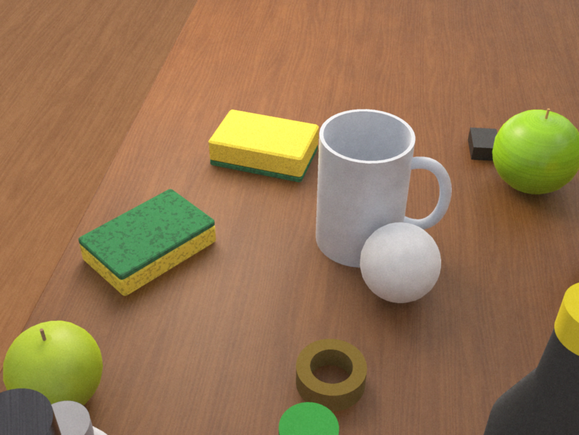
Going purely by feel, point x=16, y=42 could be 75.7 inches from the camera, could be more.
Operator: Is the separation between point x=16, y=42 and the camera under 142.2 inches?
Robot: yes
